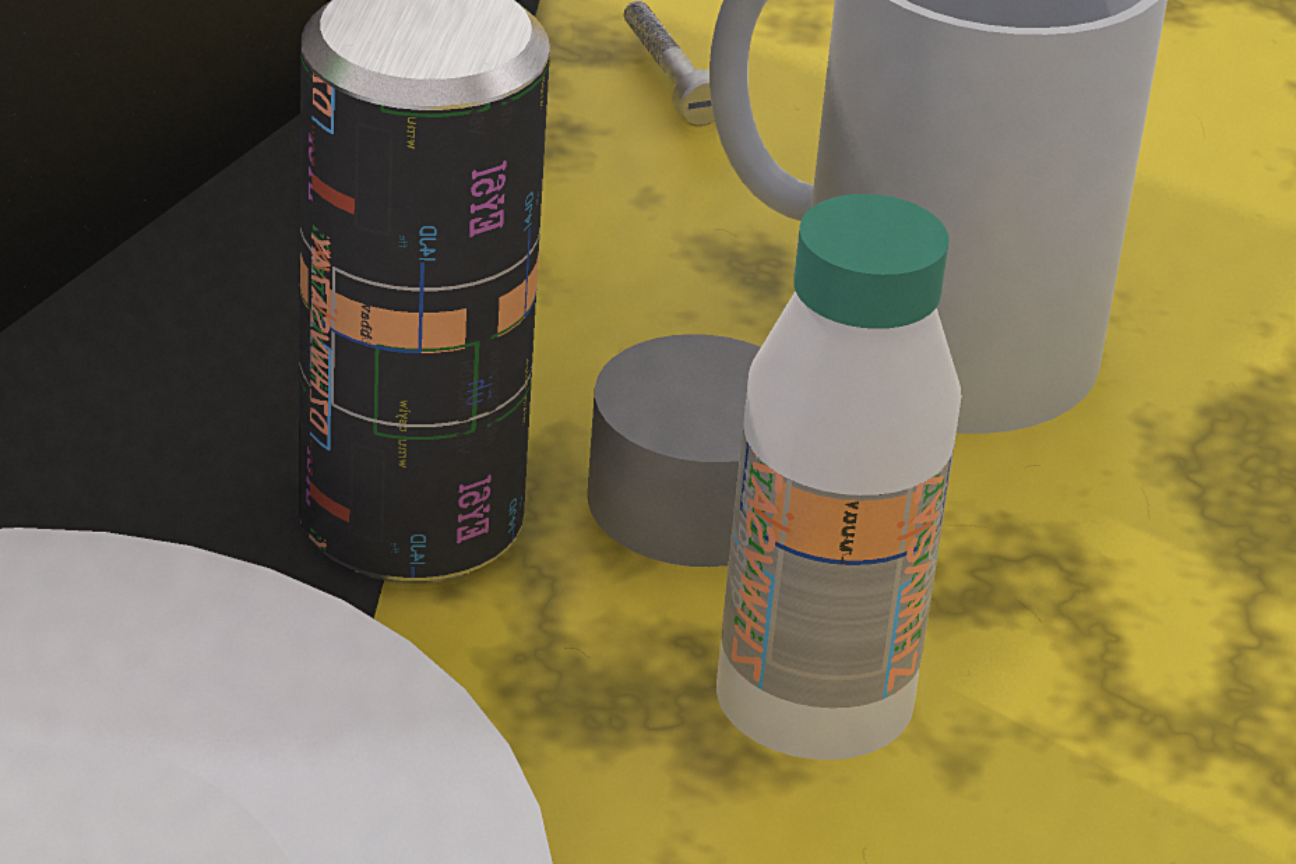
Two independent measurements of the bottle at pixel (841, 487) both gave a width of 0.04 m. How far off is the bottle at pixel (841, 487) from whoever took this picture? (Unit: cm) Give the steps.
Actual size: about 4.0 cm (from the question)
Edge pixels: (739, 463), (947, 489)
Size in the image = sqrt((947 - 739)^2 + (489 - 463)^2) = 210 px
Focal length: about 3330 px
Distance = focal length * actual size / size in the image = 3330 * 4.0 / 210 = 63.4 cm
